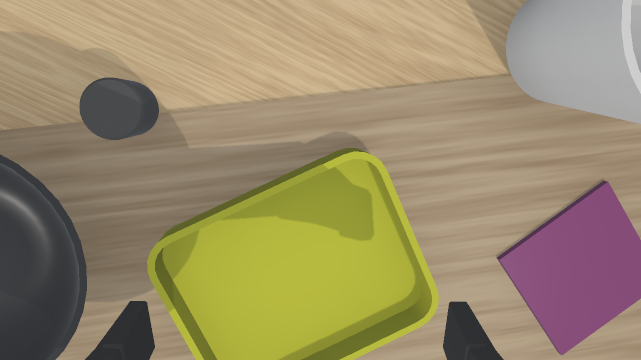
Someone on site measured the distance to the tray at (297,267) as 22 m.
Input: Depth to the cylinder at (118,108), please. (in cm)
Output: 18 cm
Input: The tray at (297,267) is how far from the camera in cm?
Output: About 22.5 cm, going by the photo. Is 22 m a typo?
